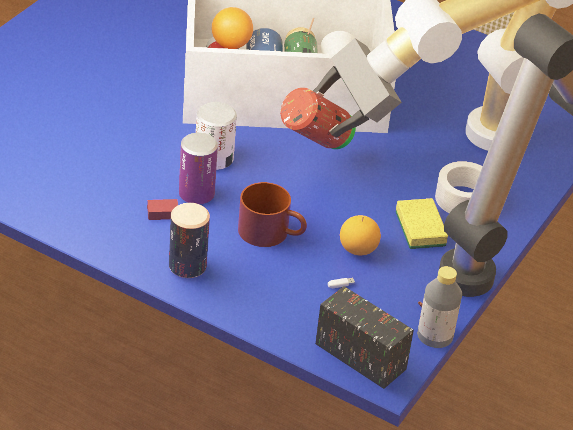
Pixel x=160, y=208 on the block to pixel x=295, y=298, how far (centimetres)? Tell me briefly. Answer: approx 31 cm
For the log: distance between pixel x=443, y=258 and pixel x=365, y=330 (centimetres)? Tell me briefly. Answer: ~30 cm
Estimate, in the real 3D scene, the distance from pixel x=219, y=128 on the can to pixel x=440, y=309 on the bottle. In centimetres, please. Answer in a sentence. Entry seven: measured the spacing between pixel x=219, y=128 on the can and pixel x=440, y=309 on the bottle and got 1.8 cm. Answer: Roughly 57 cm. The 1.8 cm figure must have the wrong number or unit.
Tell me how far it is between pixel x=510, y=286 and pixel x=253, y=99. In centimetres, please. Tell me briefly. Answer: Somewhere around 114 cm.
